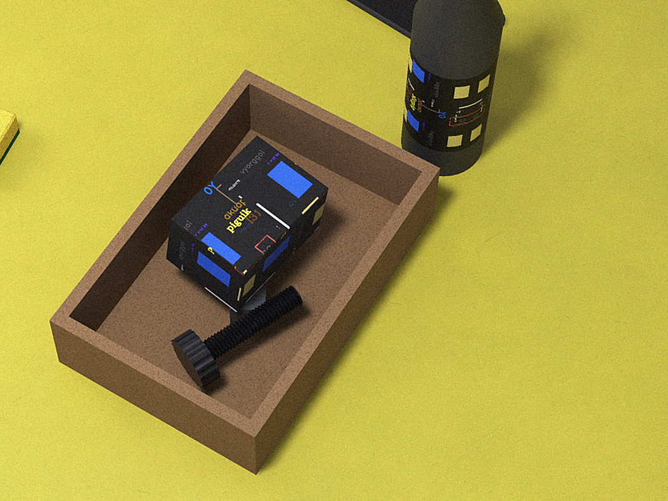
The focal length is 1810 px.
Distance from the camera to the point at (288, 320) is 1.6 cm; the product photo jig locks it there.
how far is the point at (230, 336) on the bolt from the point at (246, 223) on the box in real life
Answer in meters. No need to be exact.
I'd say 0.1 m.
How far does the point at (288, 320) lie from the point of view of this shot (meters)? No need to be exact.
I think there's been a mix-up: it looks like 1.6 m, not 1.6 cm.
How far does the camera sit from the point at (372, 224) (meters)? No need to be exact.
Looks like 1.6 m.
